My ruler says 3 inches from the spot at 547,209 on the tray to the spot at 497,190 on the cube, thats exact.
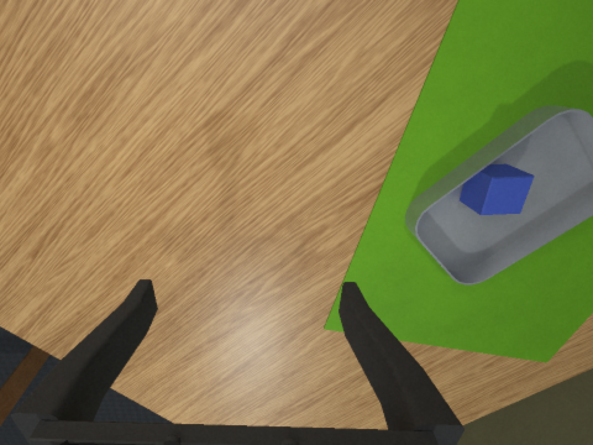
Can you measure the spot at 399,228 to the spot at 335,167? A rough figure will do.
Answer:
3 inches.
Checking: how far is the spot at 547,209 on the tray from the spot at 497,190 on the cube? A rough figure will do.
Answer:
3 inches.
